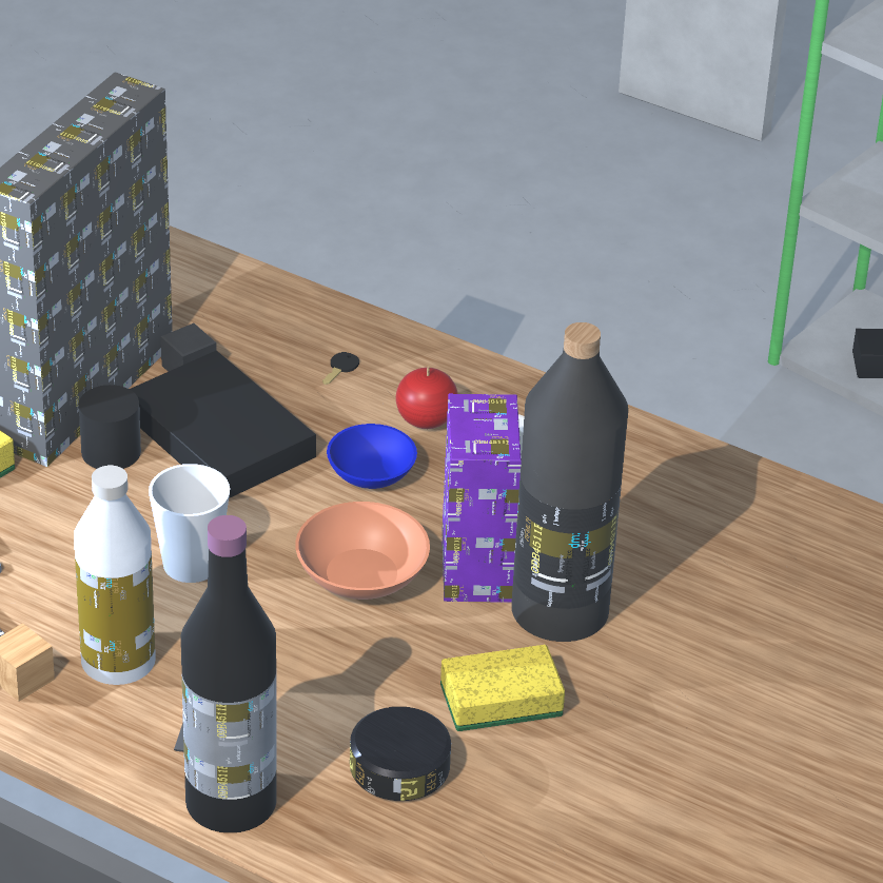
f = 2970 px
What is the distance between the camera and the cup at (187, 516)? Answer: Approximately 2.62 metres.
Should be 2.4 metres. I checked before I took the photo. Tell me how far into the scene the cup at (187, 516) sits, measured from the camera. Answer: 2.4 metres.
